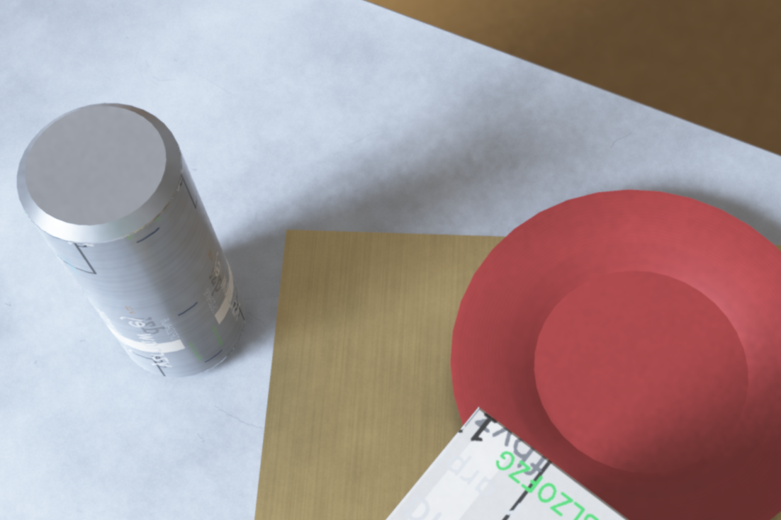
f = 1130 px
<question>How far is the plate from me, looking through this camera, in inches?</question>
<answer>19</answer>
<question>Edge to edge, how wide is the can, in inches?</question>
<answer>2.1</answer>
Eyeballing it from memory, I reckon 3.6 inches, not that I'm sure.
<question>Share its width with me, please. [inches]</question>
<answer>2.1</answer>
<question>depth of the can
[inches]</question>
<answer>14.3</answer>
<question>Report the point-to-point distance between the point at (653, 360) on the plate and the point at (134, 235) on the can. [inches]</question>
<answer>8.9</answer>
